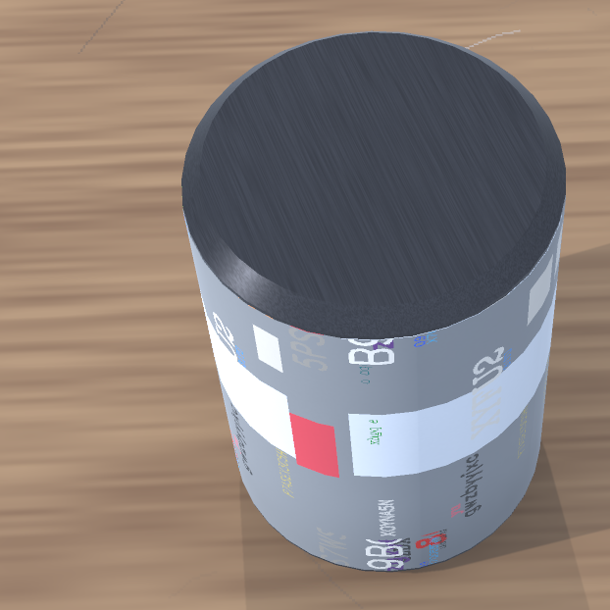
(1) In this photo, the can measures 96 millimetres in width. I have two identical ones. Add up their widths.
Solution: That comes to 192 millimetres.
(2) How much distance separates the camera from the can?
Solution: 406 millimetres from the camera.
